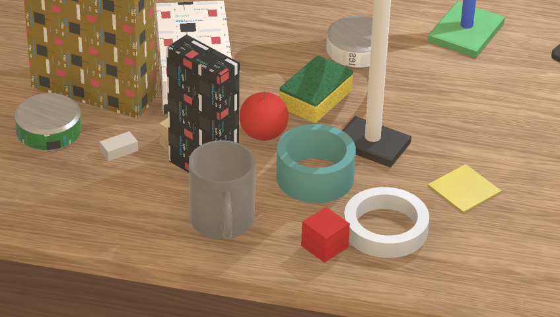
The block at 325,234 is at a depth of 2.1 meters.
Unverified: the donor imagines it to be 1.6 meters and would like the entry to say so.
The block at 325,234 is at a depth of 2.1 meters.
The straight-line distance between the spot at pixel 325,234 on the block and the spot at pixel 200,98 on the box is 0.2 meters.
